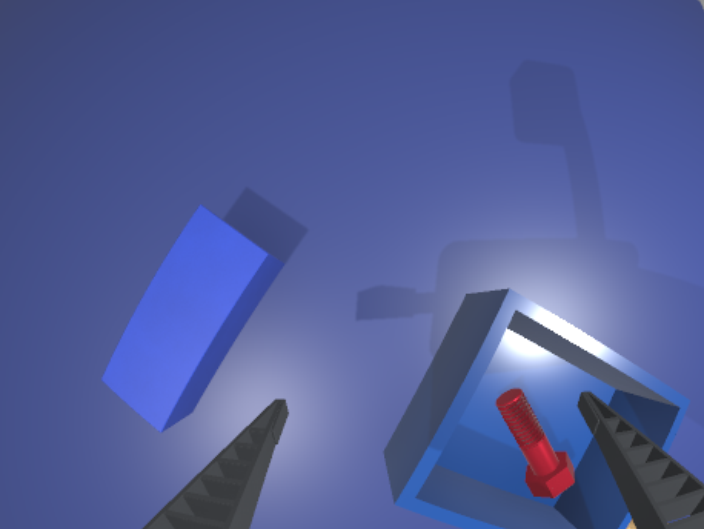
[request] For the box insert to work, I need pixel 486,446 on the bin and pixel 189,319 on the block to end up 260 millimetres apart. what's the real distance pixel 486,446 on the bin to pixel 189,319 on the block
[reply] 205 millimetres.
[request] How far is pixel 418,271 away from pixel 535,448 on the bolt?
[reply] 139 millimetres.
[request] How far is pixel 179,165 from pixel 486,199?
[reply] 220 millimetres.
